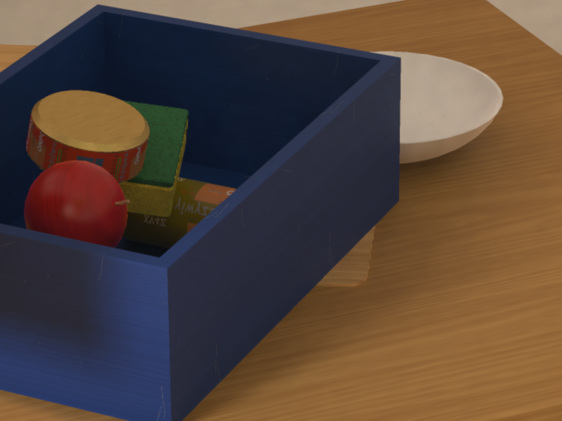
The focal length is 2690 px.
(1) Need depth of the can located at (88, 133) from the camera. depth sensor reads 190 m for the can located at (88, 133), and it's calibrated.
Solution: Roughly 190 cm. The 190 m figure must have the wrong number or unit.
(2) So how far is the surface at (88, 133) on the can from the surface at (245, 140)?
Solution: 23 cm
